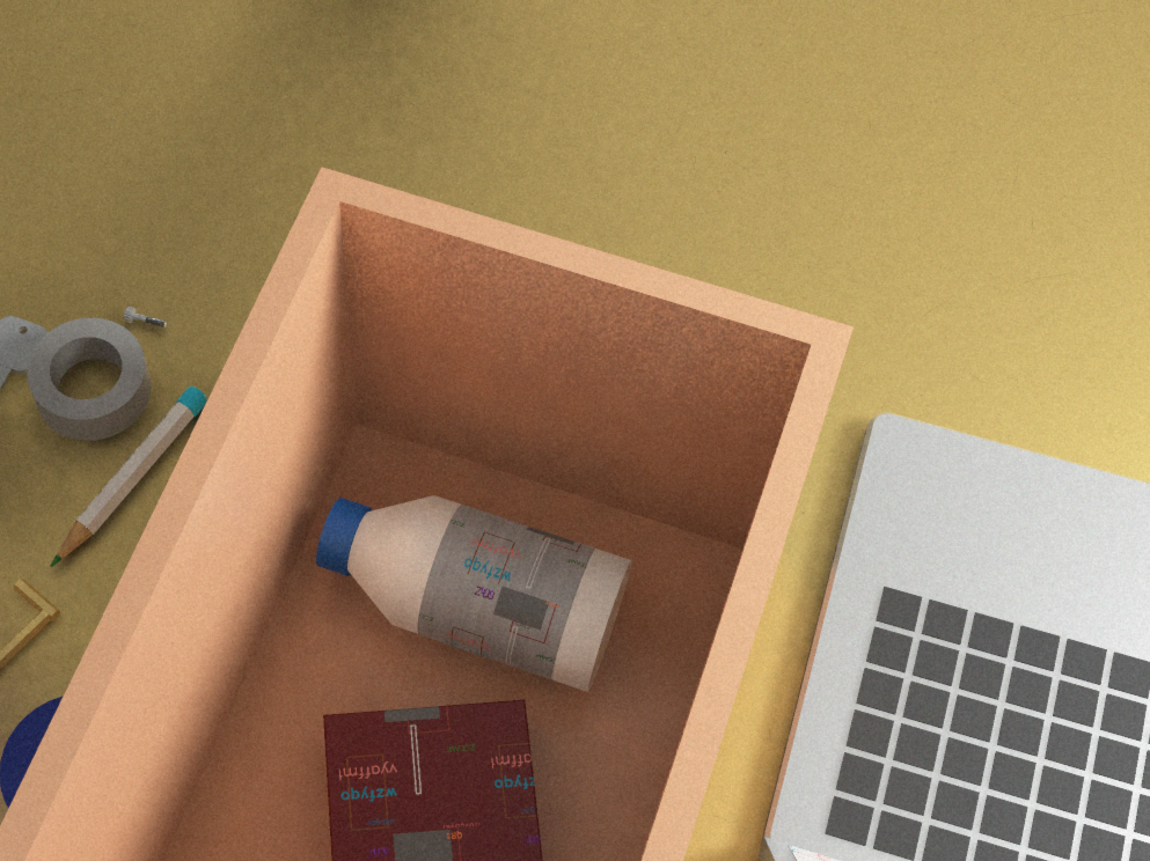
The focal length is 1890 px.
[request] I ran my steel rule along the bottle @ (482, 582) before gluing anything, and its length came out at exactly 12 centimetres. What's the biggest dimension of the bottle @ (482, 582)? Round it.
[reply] 12 centimetres
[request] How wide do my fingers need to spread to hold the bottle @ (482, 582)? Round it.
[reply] 5 centimetres
